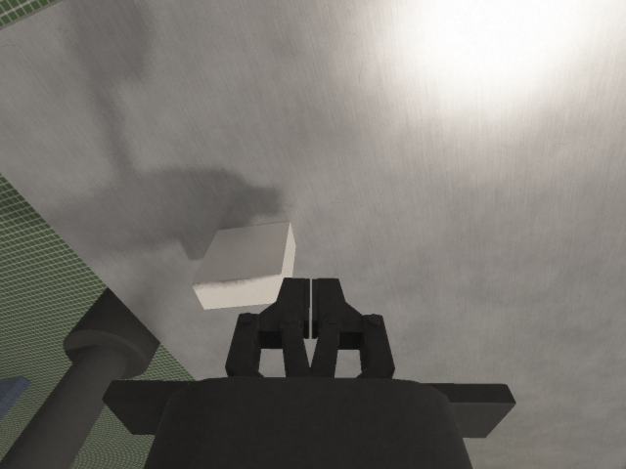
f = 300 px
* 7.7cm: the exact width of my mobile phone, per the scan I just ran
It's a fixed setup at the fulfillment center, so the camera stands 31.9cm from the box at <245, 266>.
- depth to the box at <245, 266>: 31.9cm
